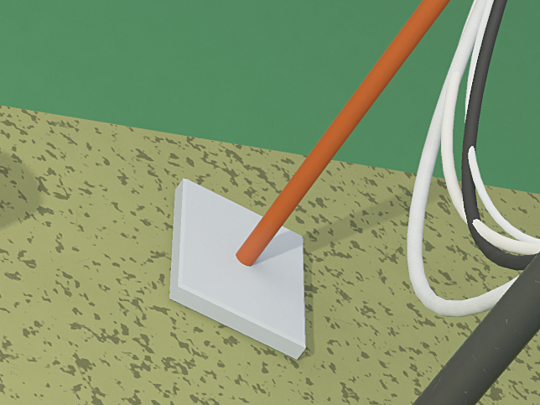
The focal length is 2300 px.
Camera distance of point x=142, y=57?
About 10 ft

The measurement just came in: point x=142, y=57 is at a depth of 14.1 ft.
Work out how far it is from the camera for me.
14.1 ft

